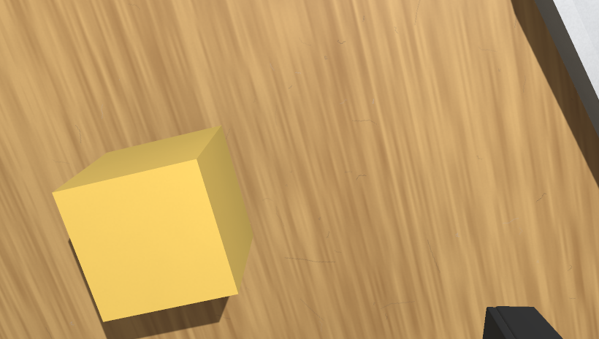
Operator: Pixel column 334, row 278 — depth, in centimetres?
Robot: 23.6 centimetres.
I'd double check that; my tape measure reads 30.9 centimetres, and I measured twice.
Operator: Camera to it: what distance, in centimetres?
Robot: 30.9 centimetres.
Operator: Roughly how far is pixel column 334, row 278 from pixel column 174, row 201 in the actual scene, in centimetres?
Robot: 11.9 centimetres.
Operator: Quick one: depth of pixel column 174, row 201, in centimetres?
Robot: 22.9 centimetres.
